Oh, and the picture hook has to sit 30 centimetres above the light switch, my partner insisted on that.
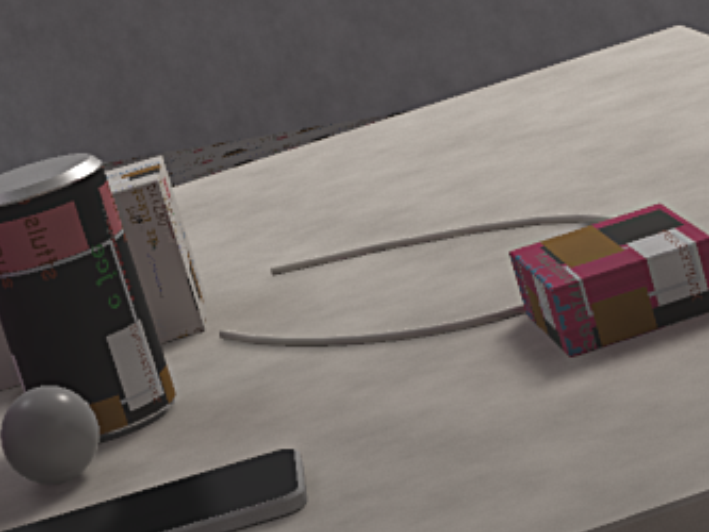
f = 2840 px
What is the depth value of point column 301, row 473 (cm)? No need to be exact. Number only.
112
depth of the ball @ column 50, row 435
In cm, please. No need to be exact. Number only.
121
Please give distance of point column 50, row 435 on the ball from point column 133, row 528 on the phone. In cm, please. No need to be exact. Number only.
11
